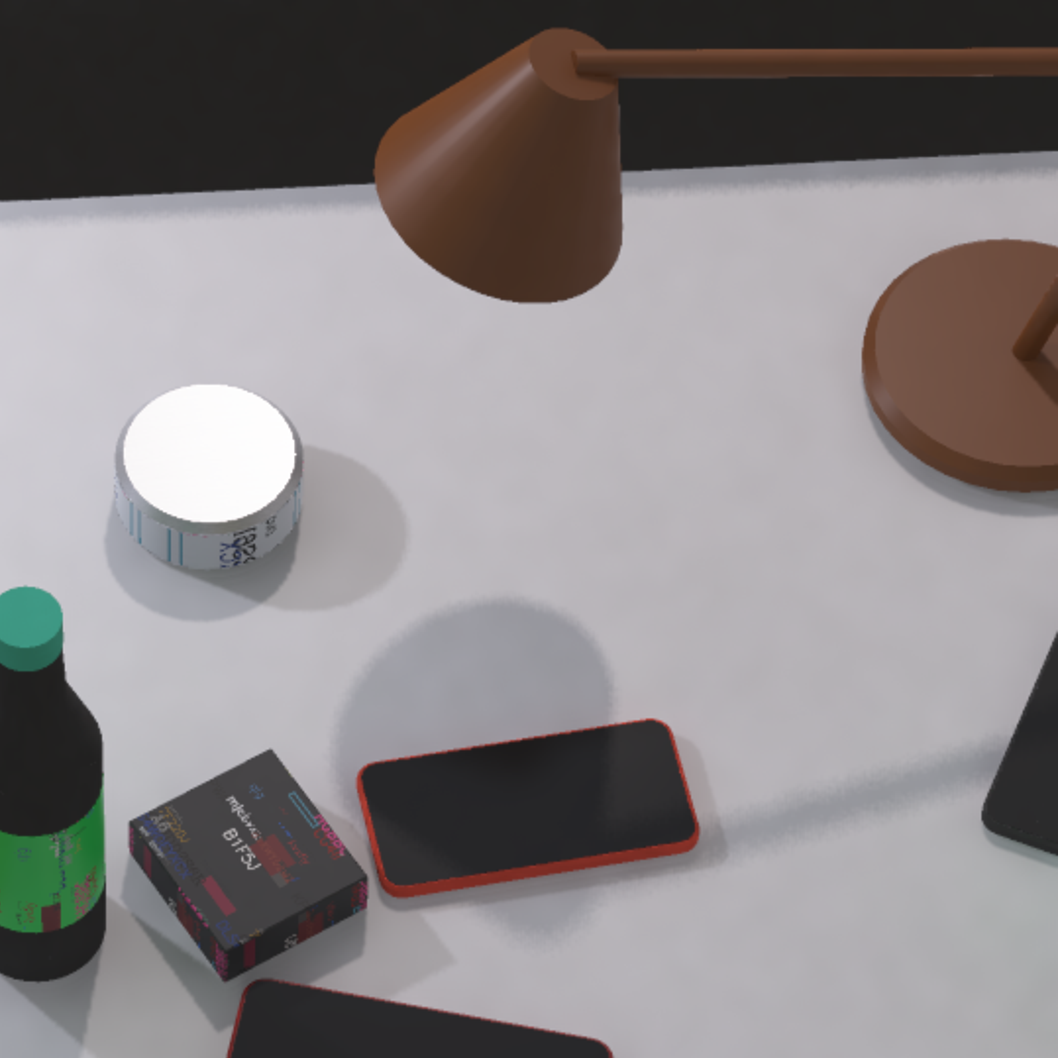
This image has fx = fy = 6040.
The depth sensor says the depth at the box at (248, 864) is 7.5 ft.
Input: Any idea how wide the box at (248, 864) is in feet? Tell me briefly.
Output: 0.2 ft
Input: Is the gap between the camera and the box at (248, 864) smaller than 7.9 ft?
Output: Yes.
